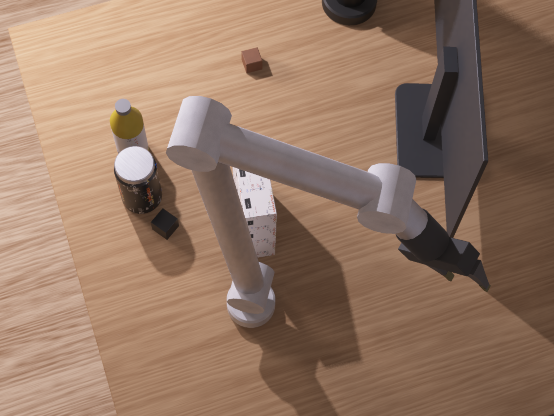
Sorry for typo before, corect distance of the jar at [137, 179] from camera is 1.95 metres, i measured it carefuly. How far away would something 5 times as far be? It works out to 9.75 metres.
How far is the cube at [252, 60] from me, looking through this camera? Depth: 2.2 metres.
